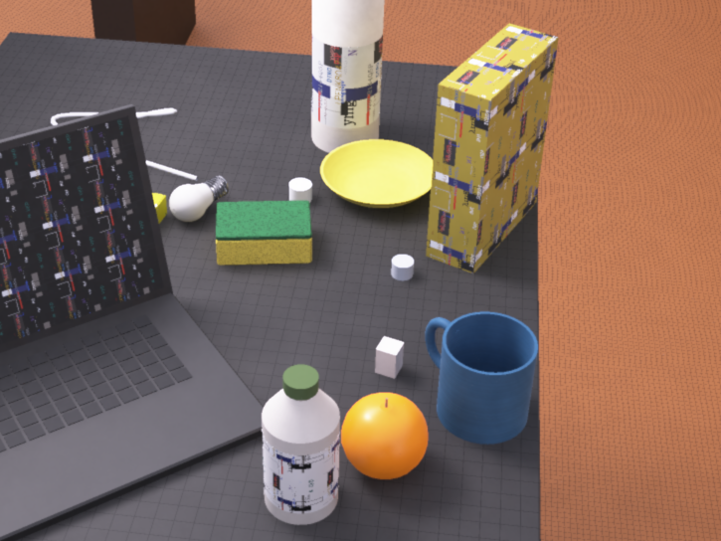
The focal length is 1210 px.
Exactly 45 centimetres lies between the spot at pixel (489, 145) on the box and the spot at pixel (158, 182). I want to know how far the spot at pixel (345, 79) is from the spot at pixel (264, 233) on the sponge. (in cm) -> Straight line: 25.7 centimetres.
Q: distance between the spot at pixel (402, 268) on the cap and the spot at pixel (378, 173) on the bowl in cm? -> It comes to 21.4 centimetres.
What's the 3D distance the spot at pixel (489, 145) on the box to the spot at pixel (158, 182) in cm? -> Straight line: 45 centimetres.
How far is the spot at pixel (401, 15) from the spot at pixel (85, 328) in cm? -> Straight line: 274.5 centimetres.
